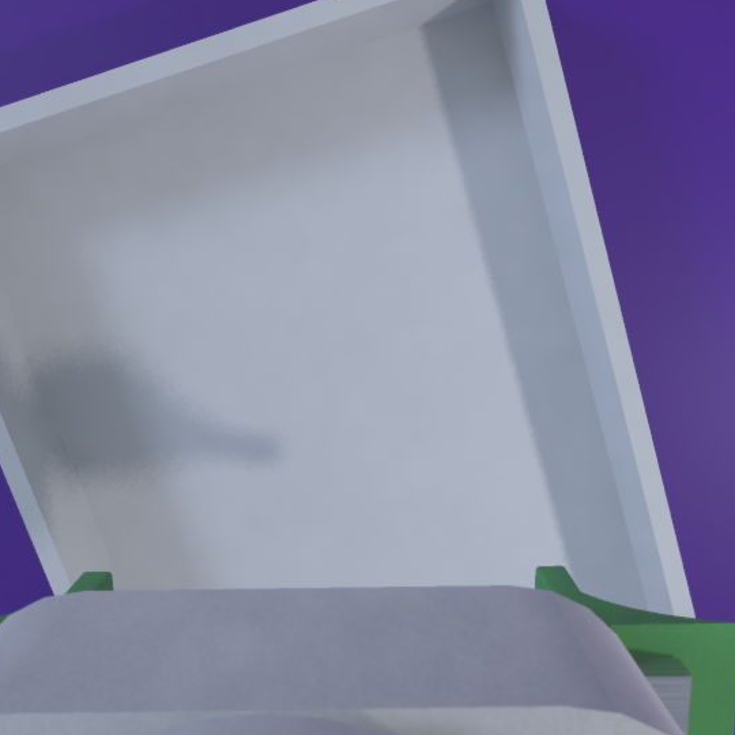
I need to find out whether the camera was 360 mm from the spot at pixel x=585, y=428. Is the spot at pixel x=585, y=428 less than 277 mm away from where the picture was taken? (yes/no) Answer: Yes.
